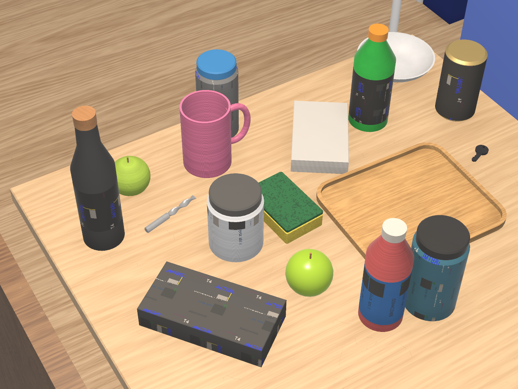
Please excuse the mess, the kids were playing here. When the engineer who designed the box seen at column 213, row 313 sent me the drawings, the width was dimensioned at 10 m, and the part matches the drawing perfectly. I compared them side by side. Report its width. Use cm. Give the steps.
10 m can't be right, so I'll go by the picture.
Depth ≈ 122.4 cm
Endpoints: (199, 345), (222, 280)
Size in the image = √((222 − 199)² + (345 − 280)²) = 69 px
Focal length ≈ 930 px
Physical size = depth × size in the image ÷ focal length = 122.4 × 69 ÷ 930 = 9.1 cm
